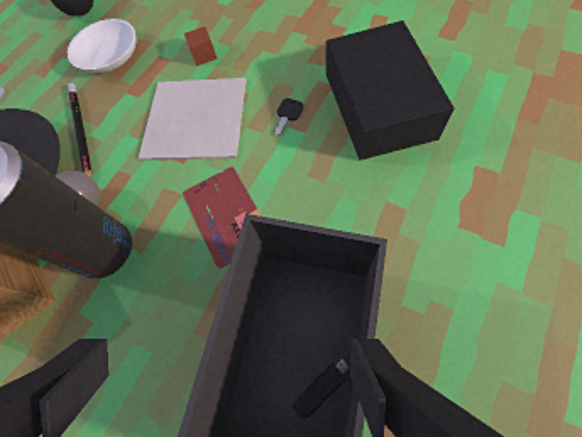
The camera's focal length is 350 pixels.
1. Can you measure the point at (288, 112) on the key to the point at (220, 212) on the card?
roughly 12.2 cm
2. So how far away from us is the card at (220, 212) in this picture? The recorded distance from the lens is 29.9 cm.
29.9 cm
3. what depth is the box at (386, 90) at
roughly 28 cm
